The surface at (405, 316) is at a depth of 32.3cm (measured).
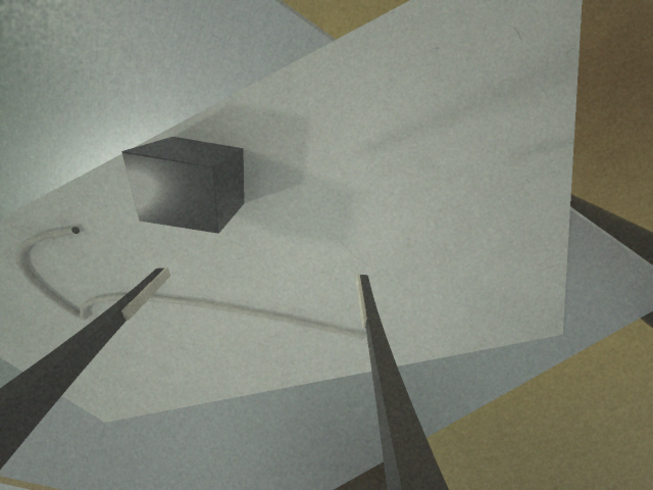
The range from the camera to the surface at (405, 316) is 32.3cm.
